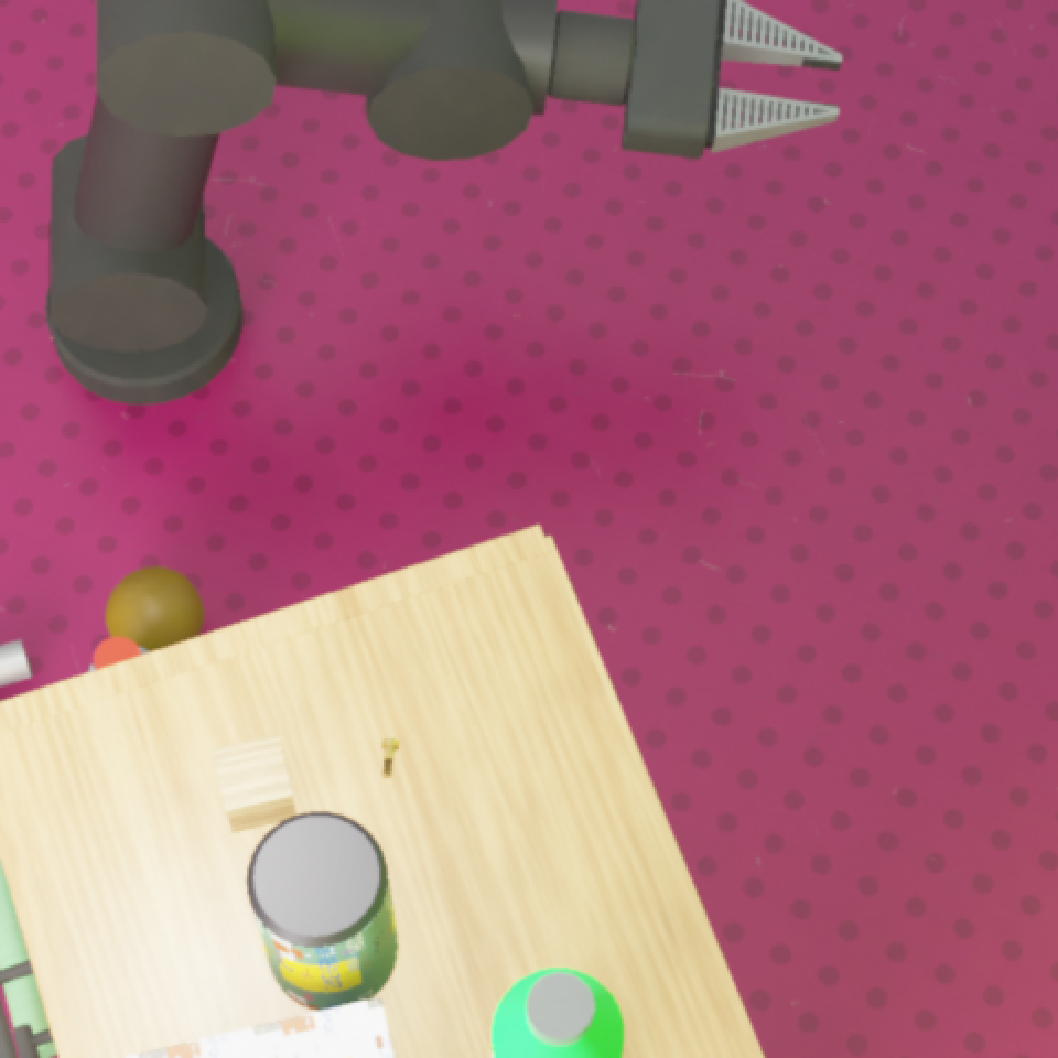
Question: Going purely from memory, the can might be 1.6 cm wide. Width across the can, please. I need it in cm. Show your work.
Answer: Depth ≈ 120.4 cm
Endpoints: (257, 925), (390, 892)
Size in the image = √((390 − 257)² + (925 − 892)²) = 137 px
Focal length ≈ 2610 px
Real size = depth × size in the image ÷ focal length = 120.4 × 137 ÷ 2610 = 6.3 cm
